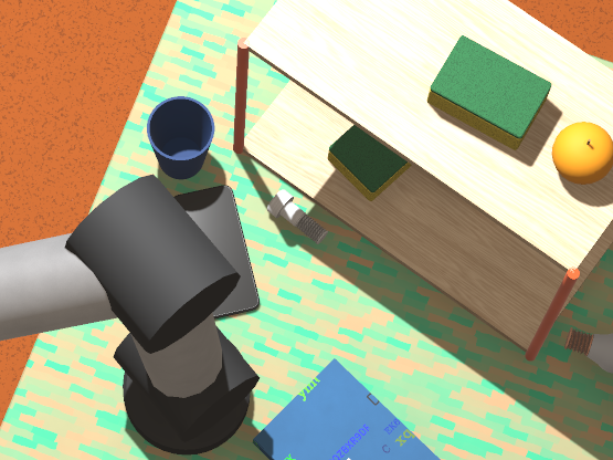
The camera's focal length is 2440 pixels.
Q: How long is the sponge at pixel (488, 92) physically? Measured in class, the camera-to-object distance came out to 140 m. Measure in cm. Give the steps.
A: 140 m can't be right, so I'll go by the picture.
Distance ≈ 240.3 cm
Edges: (442, 67), (535, 118)
Size in pixels = √((535 - 442)² + (118 - 67)²) = 106 px
Actual size = distance × size in pixels / focal length = 240.3 × 106 / 2440 = 10.4 cm
